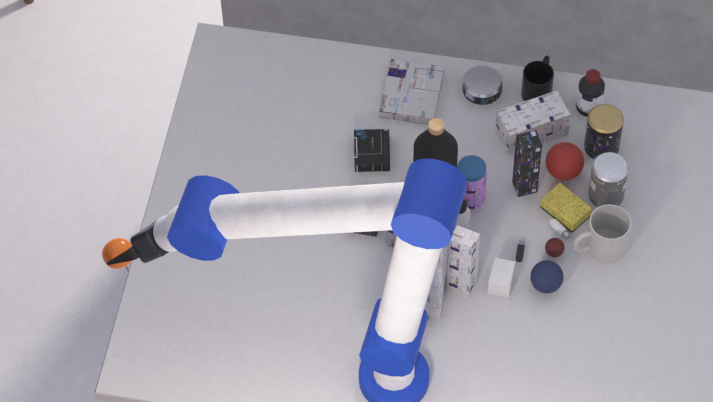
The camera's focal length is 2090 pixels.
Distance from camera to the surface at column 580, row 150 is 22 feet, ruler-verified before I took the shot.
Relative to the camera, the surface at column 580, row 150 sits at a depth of 22 feet.
